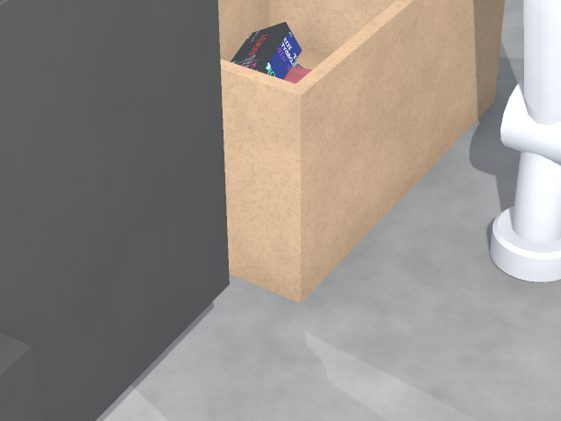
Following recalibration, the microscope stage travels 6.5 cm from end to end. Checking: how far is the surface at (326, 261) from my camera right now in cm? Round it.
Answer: The surface at (326, 261) sits about 122 cm away.
